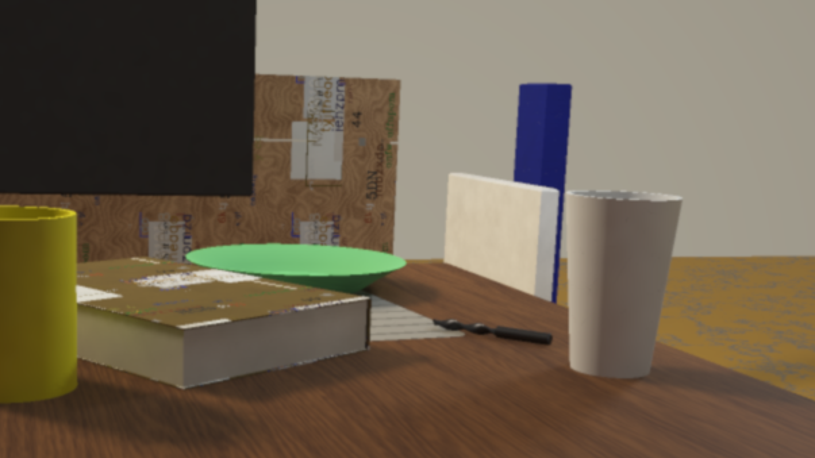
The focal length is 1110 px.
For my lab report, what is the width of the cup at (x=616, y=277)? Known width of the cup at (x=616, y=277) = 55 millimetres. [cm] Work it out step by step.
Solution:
Physical size ≈ 5.5 cm (as stated)
There's nothing to calculate: the width is 5.5 cm.
